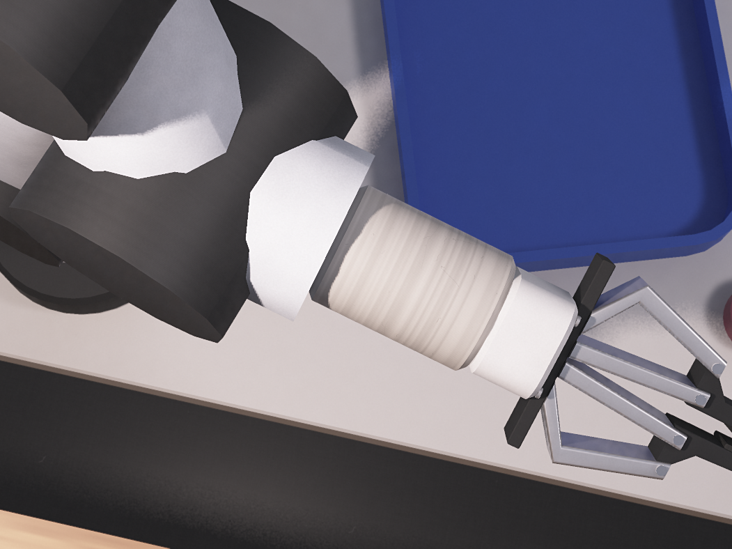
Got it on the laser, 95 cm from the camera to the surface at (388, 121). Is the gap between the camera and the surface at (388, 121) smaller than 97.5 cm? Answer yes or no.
Yes

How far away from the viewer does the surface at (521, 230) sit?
Around 92.9 cm

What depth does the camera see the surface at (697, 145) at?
Around 94.7 cm

